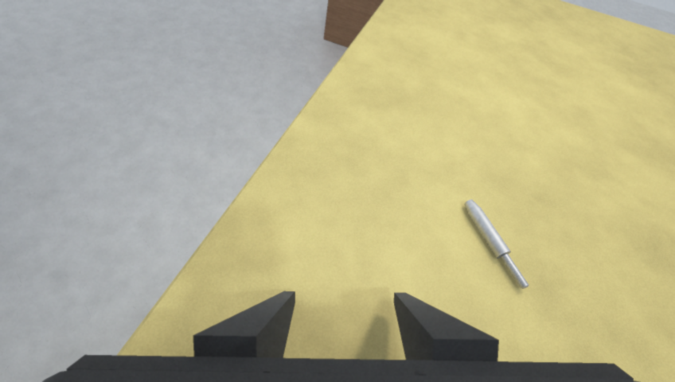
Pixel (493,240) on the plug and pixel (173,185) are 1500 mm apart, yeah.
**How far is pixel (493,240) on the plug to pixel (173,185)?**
1500 mm

